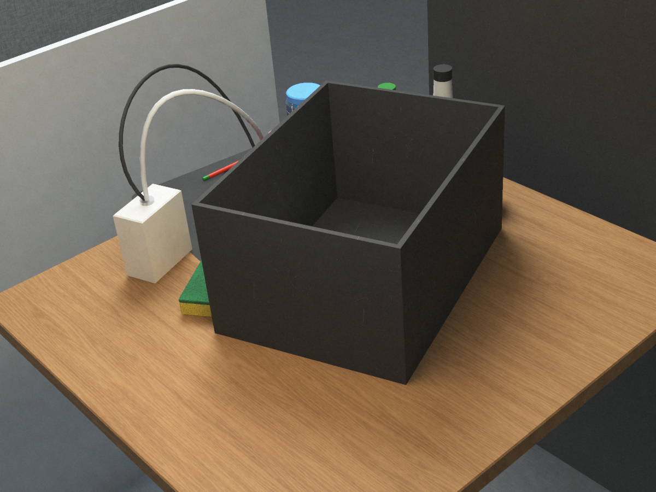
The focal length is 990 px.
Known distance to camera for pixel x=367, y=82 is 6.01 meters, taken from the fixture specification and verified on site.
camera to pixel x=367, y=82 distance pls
6.01 meters
